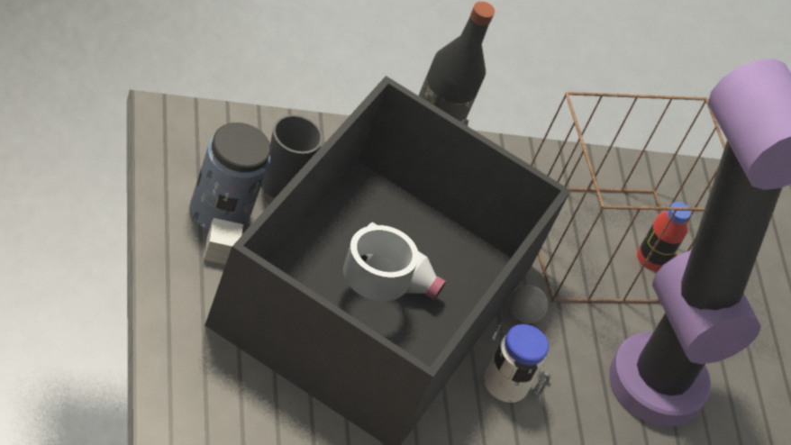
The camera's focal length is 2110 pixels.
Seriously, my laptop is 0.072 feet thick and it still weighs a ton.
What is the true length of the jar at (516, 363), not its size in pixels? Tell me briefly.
0.4 feet.
